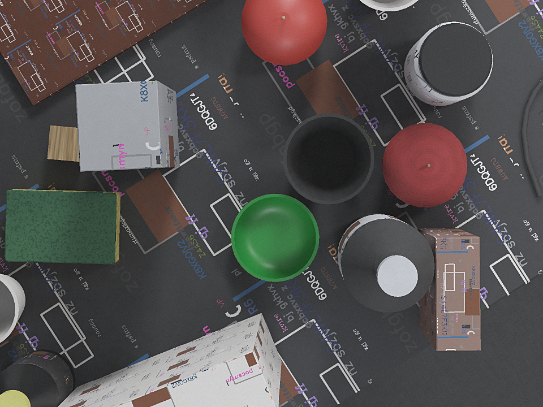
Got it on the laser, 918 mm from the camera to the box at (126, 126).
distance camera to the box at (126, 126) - 918 mm.
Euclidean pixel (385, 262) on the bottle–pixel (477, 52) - 177 mm.
